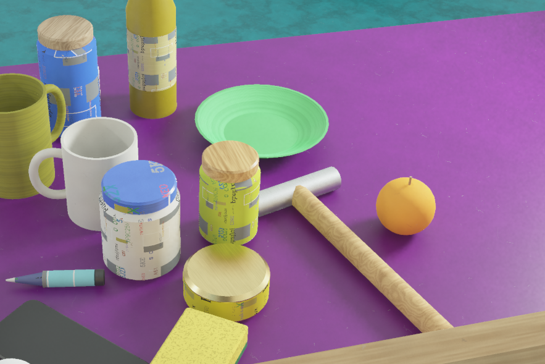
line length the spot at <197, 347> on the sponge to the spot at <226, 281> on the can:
3.3 inches
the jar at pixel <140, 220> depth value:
35.5 inches
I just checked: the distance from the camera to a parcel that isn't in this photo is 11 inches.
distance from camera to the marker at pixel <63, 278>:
36.6 inches
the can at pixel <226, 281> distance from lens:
35.8 inches
